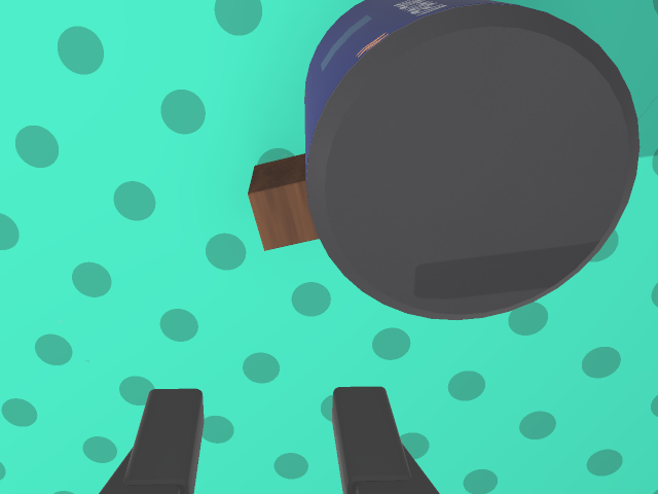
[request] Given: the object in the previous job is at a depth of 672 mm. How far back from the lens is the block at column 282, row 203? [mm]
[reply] 217 mm
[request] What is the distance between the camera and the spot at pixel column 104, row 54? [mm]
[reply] 227 mm
